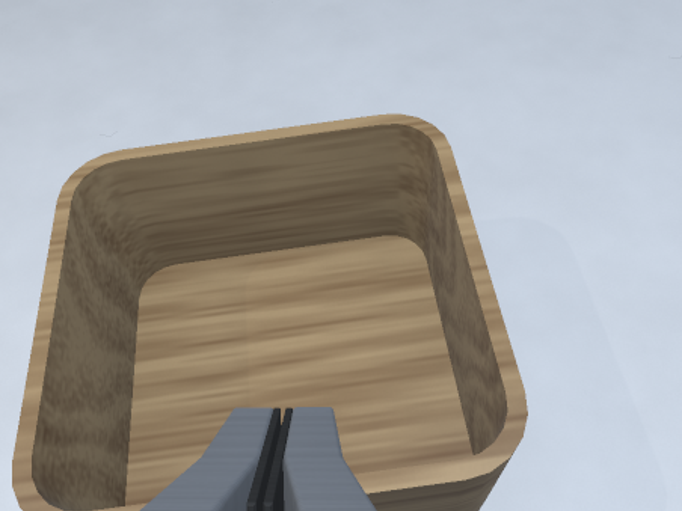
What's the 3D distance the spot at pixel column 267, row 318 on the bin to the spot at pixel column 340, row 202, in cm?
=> ~6.4 cm.
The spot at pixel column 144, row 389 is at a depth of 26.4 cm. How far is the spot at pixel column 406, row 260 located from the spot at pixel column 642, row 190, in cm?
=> ~12.9 cm.
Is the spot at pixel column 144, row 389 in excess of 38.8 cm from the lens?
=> Nope.
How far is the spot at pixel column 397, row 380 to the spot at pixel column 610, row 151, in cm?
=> ~17.8 cm.
